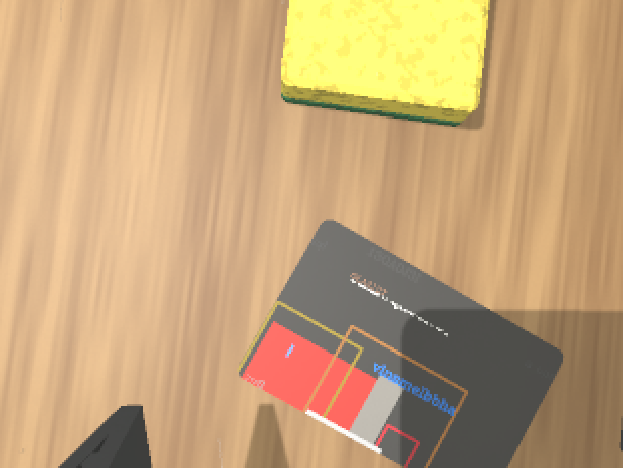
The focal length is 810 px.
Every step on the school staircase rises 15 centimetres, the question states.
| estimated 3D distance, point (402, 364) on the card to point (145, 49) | 12.2 centimetres |
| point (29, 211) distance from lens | 24.2 centimetres |
